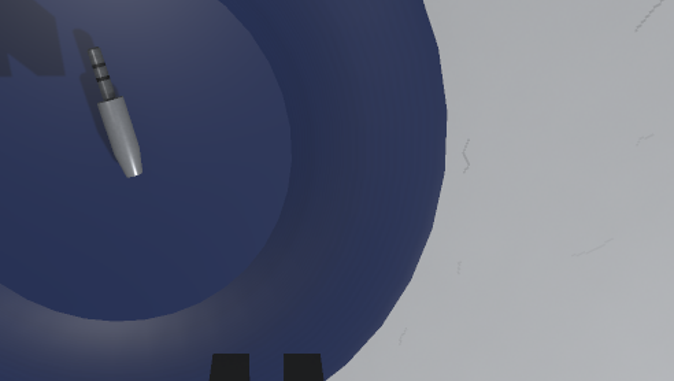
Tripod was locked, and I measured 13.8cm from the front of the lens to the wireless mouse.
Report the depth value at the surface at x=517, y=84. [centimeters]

16.7

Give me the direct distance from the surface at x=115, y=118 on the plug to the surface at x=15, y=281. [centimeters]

6.4

